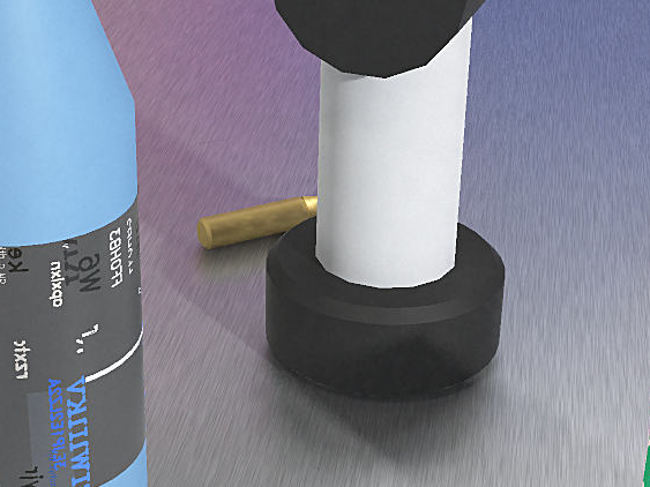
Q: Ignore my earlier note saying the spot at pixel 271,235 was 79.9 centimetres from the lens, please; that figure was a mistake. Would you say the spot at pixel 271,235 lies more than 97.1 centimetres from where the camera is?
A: No
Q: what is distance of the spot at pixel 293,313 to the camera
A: Around 52.3 centimetres
